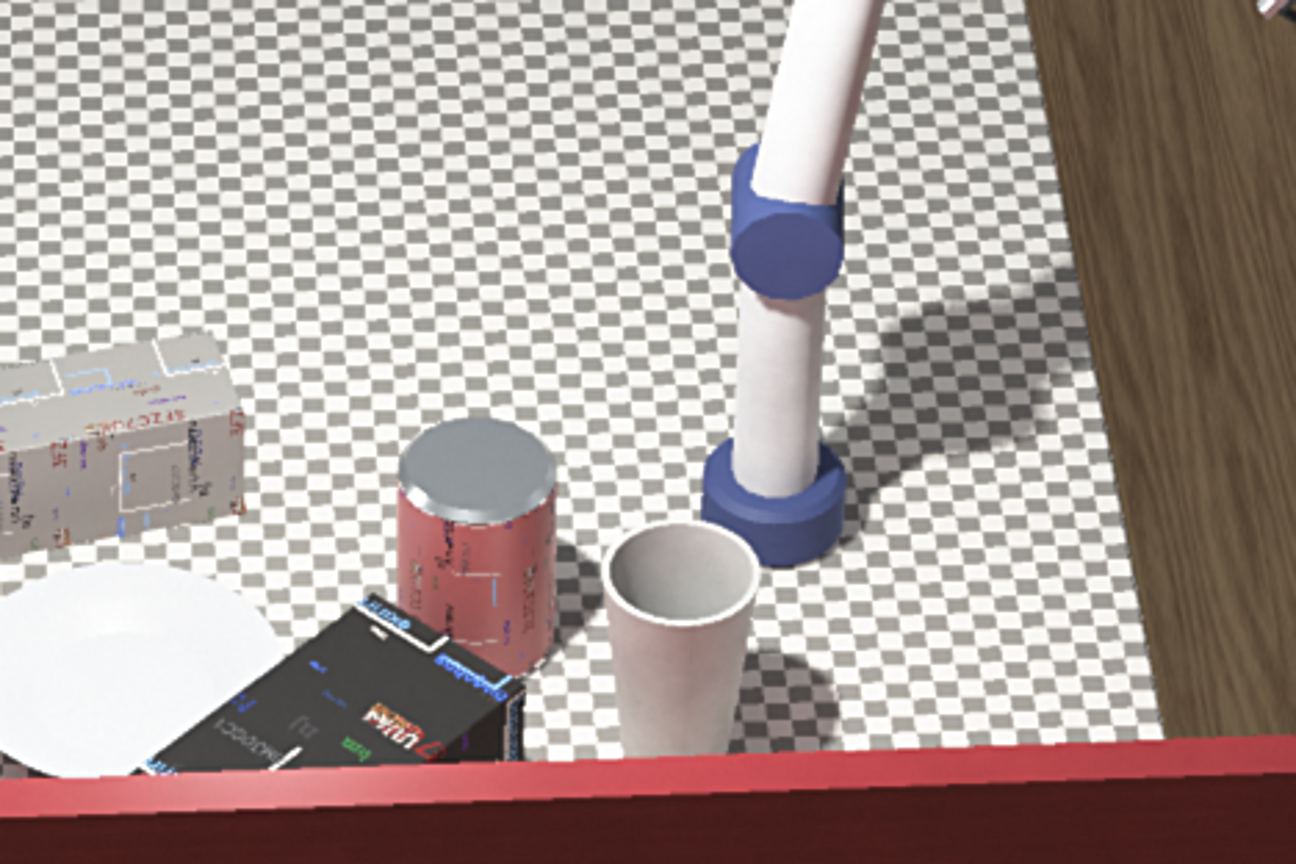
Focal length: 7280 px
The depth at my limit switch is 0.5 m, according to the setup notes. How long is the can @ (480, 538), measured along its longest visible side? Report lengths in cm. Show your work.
Distance: about 336.7 cm
Opposite edges: (476, 416), (476, 654)
Size in the image = 654 - 416 = 238 px
True size = distance * size in the image / focal length = 336.7 * 238 / 7280 = 11.0 cm
